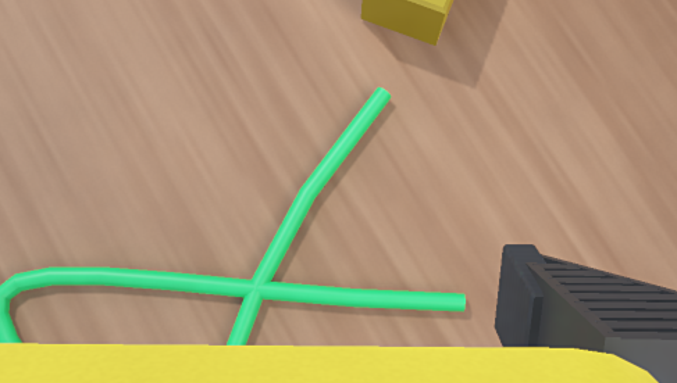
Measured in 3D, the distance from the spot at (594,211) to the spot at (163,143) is 13.7 centimeters.
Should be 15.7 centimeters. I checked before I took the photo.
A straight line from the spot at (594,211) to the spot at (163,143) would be 15.7 centimeters long.
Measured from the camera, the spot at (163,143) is 30 centimeters away.
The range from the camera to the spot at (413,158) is 29.9 centimeters.
